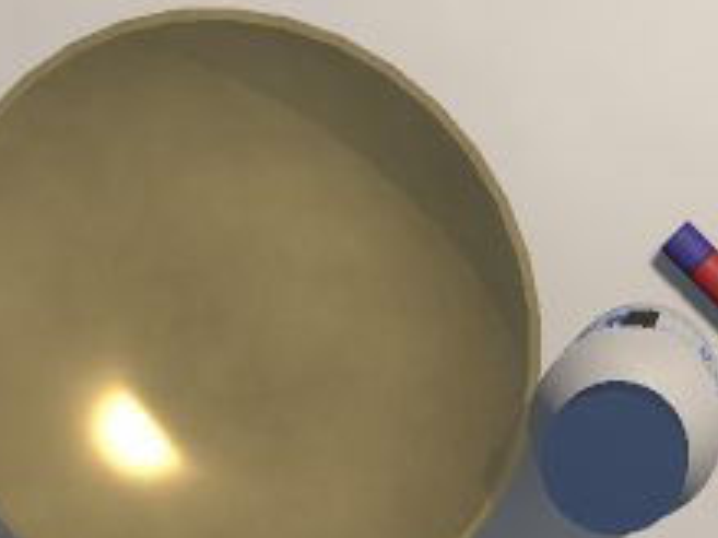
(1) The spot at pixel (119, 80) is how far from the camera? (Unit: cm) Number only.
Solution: 31.9
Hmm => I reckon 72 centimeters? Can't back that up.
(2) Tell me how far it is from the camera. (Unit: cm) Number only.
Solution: 31.9
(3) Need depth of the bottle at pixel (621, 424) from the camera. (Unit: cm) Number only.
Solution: 20.2
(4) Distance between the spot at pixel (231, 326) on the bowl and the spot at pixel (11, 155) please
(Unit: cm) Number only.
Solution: 7.5
